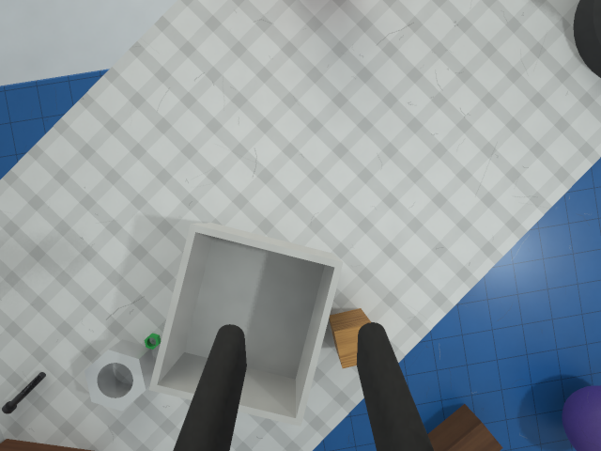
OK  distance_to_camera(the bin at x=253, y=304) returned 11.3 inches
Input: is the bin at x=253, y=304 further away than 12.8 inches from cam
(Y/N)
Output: N
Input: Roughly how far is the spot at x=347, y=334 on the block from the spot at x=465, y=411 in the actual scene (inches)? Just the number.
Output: 5.4
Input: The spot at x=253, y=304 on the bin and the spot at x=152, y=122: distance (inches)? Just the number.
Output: 6.9
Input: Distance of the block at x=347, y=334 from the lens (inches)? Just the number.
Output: 9.8
